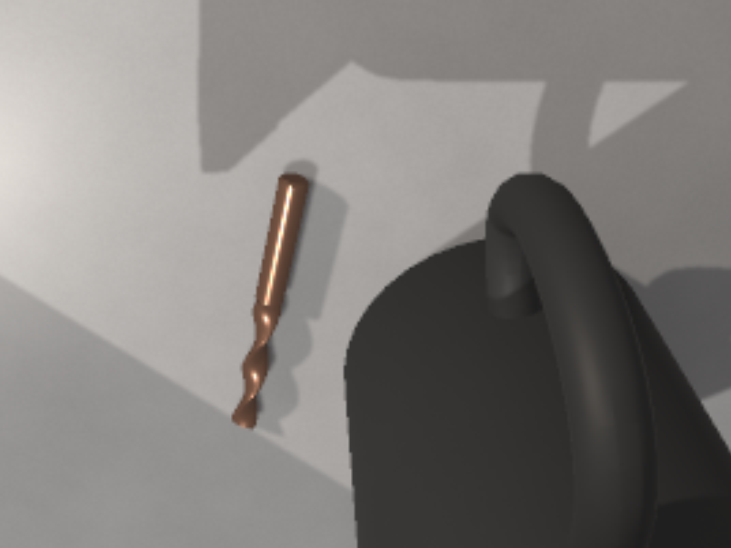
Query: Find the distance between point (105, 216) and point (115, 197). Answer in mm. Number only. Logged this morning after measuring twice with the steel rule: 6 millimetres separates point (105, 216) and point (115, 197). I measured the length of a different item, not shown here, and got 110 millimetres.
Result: 6
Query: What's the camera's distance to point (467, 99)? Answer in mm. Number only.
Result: 202
